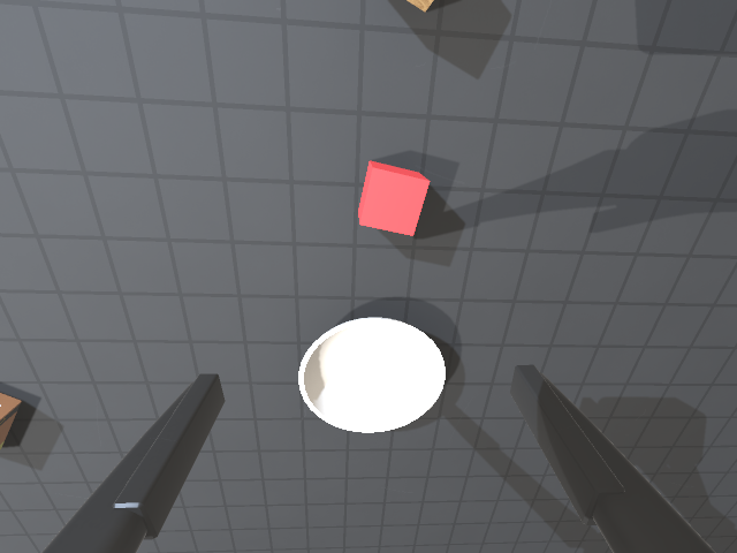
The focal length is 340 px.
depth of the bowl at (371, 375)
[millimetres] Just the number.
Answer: 216
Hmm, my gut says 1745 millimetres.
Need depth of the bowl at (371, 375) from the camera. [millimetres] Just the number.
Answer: 216
